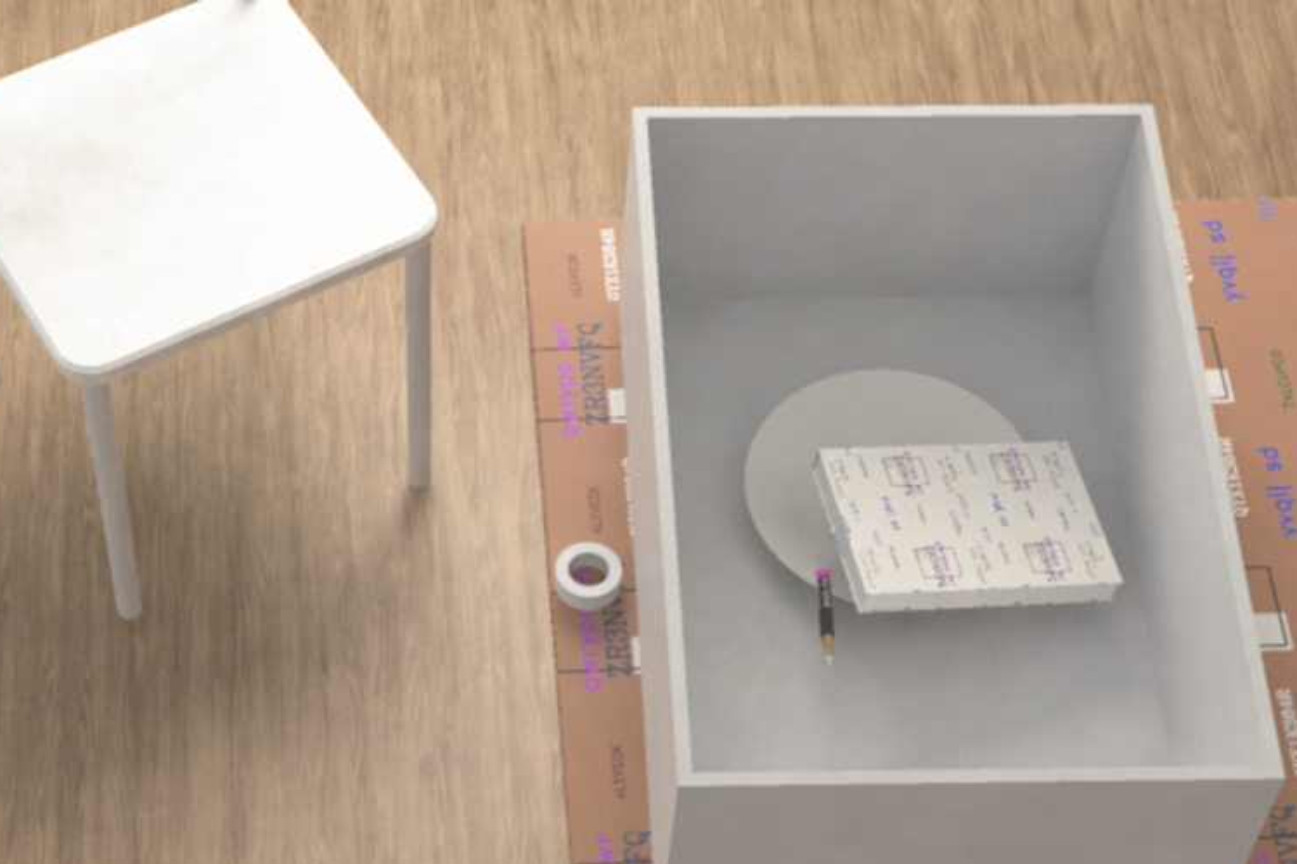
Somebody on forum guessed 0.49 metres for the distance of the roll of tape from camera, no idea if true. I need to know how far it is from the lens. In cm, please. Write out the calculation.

True span ≈ 4.9 cm
Opposite edges: (557, 573), (621, 579)
Span in pixels = √((621 - 557)² + (579 - 573)²) = 64 px
Focal length ≈ 2970 px
Depth = focal length × true span / span in pixels = 2970 × 4.9 / 64 = 227.4 cm
